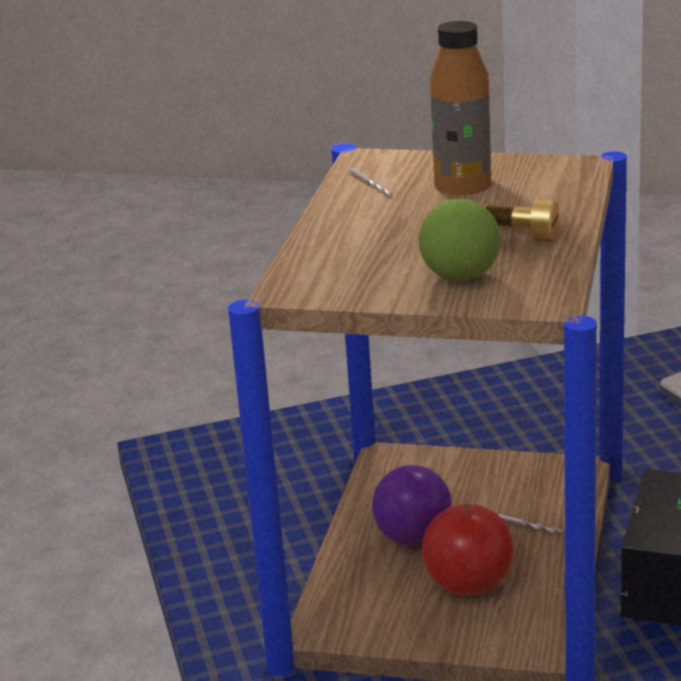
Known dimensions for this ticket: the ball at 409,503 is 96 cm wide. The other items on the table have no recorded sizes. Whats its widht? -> It looks closer to 6.5 cm, so I'd double-check that 96 cm.
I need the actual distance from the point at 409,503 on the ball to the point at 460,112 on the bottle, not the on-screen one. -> About 31.9 cm apart.
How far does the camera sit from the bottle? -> Roughly 117.6 cm from the viewpoint.
